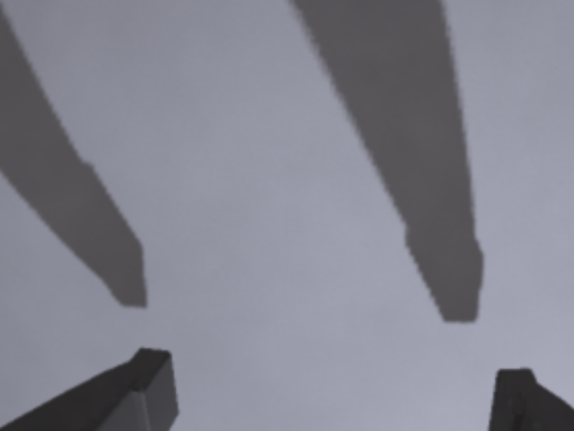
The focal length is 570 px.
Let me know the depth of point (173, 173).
14 cm
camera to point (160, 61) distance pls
13.3 cm
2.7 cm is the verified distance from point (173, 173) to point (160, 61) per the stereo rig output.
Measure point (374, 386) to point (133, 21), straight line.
11 cm
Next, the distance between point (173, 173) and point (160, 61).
2.7 cm
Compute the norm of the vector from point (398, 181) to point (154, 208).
6.1 cm
